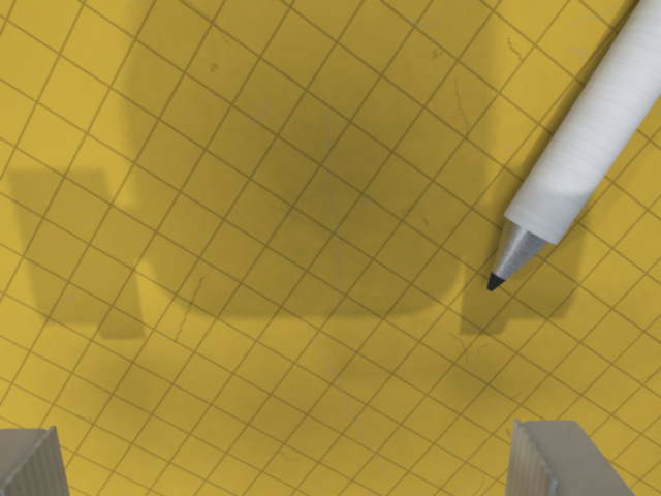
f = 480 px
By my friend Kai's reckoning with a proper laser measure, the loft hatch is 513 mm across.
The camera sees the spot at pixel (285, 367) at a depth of 135 mm.
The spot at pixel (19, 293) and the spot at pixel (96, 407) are 38 mm apart.
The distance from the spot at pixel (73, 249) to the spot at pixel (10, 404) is 53 mm.
